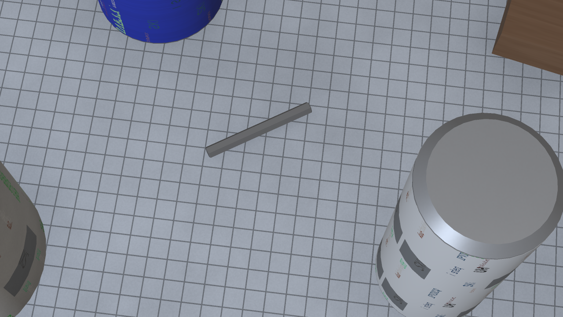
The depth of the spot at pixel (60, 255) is 0.46 m.
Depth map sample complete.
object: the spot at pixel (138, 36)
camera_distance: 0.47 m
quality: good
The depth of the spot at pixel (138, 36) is 0.47 m.
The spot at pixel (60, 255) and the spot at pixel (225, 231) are 0.08 m apart.
